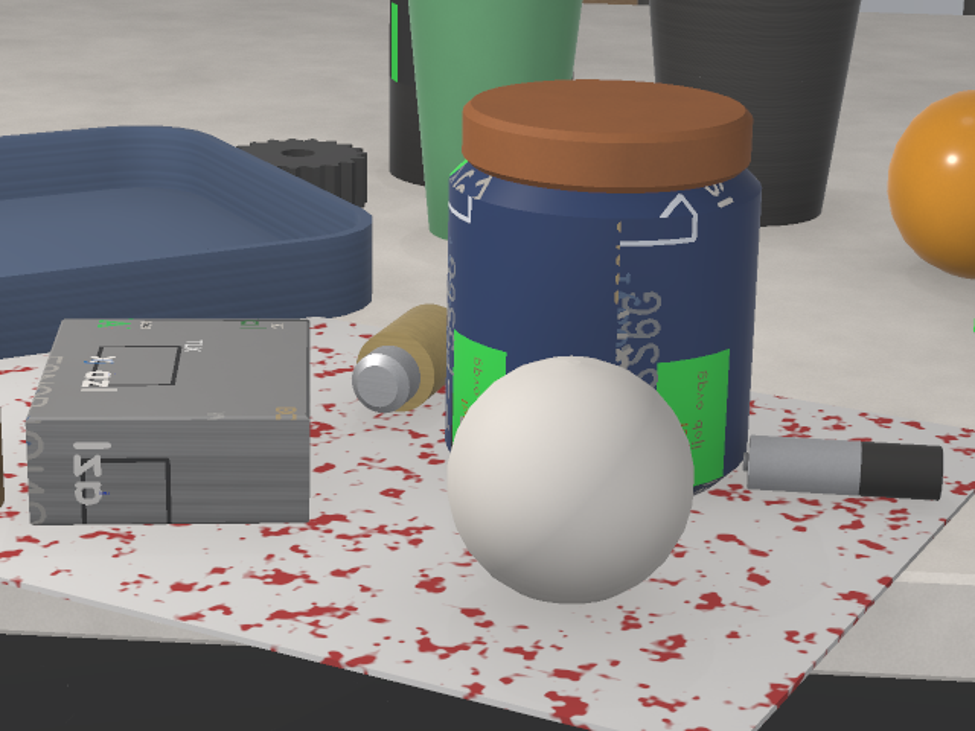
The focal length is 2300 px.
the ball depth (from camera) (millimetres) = 500
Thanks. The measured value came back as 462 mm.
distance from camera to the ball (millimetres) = 462
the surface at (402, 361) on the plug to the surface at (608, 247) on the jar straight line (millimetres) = 94
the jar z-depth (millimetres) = 520
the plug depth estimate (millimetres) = 595
